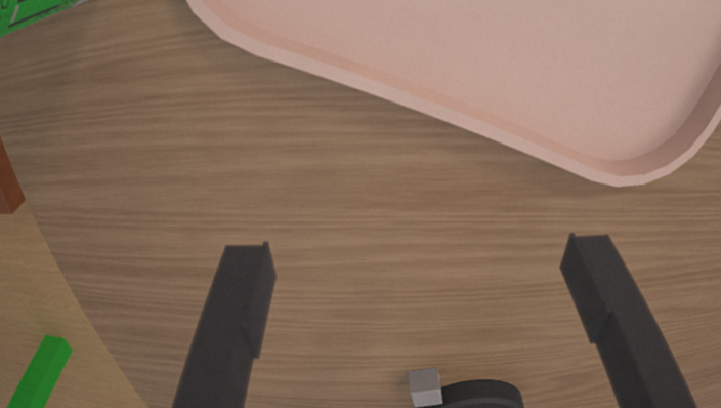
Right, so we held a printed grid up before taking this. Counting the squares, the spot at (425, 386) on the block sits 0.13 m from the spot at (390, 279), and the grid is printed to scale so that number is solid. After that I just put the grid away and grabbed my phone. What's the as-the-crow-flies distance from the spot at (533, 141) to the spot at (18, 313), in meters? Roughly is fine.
3.03 m
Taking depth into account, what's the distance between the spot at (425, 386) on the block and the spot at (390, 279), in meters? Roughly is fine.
0.13 m
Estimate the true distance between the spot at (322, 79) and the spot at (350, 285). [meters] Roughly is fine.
0.17 m
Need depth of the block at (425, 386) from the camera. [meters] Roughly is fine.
0.4 m
